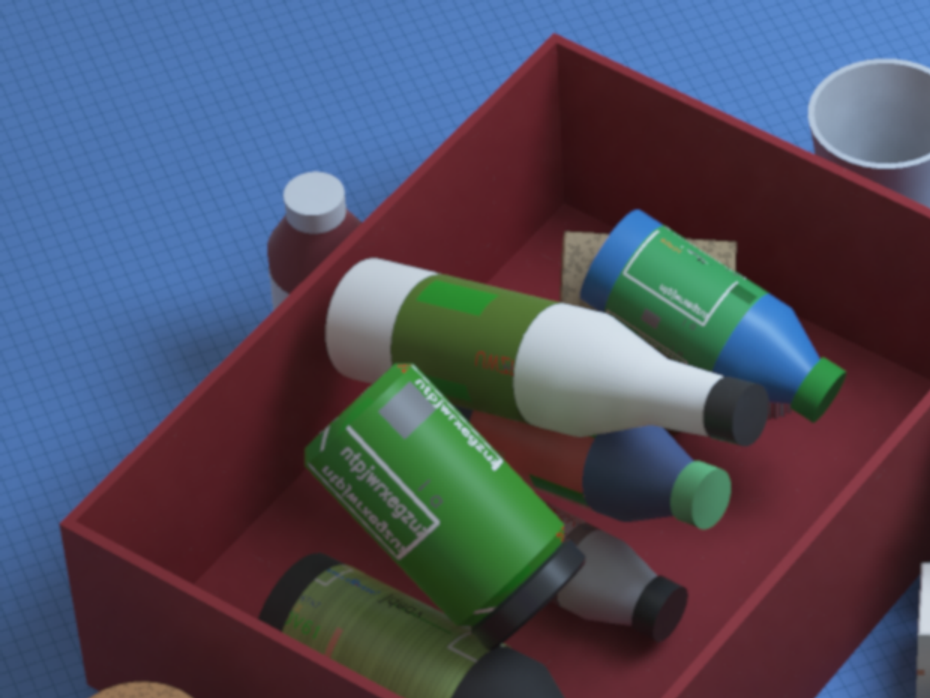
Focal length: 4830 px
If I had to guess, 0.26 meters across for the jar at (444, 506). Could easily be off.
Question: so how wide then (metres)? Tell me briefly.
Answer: About 0.07 meters across.

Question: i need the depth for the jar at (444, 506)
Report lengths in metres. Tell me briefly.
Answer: 2.22 meters.

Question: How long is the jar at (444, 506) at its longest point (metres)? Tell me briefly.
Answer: Maybe 0.13 meters.

